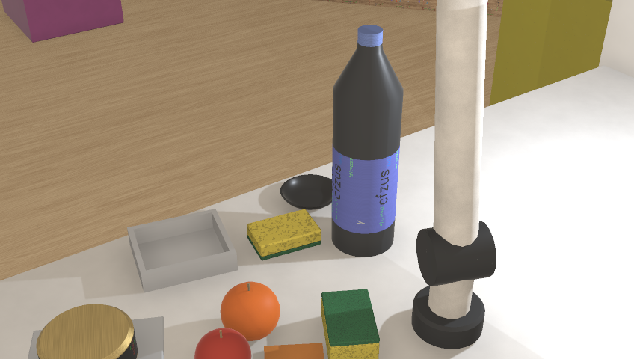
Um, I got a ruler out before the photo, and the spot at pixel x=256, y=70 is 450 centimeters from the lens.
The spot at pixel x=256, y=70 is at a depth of 450 centimeters.
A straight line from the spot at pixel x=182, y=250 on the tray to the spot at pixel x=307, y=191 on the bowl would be 28.2 centimeters long.
